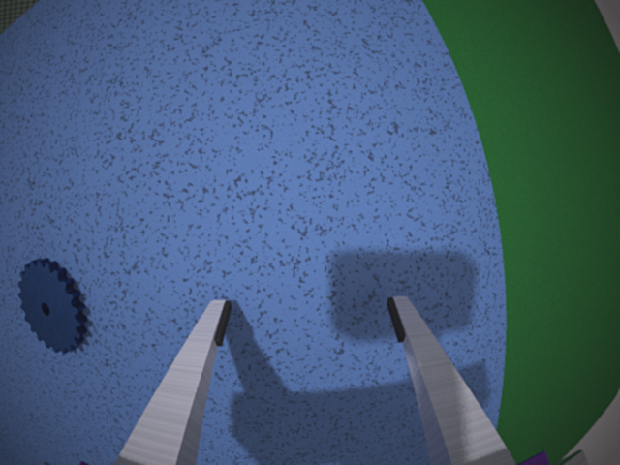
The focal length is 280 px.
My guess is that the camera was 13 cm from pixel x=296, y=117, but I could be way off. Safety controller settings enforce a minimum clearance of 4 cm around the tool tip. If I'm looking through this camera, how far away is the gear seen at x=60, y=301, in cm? 9.6
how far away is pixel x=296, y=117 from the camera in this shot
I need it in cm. 11.1
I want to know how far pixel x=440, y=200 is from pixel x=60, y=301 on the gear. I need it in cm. 19.9
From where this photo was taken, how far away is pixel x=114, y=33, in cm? 9.2
